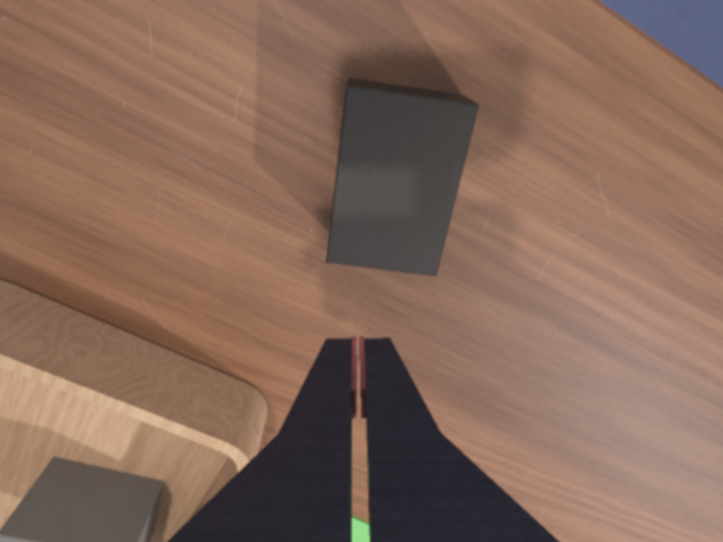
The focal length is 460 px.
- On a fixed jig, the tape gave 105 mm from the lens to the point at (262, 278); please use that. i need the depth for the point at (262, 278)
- It's 105 mm, as stated.
